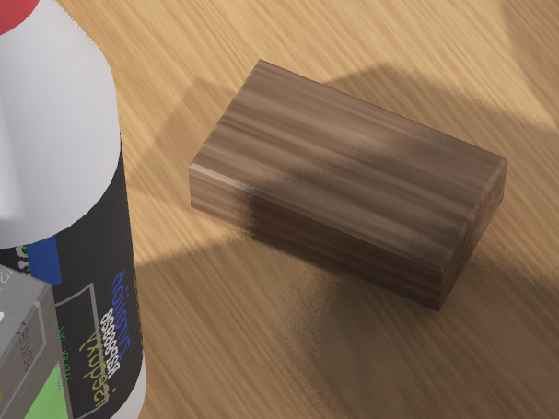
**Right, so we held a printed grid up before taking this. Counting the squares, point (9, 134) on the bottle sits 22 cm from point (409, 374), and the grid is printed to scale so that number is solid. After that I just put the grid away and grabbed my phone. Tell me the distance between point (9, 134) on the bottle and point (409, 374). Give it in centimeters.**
22 cm

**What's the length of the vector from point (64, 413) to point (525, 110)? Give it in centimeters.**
27 cm

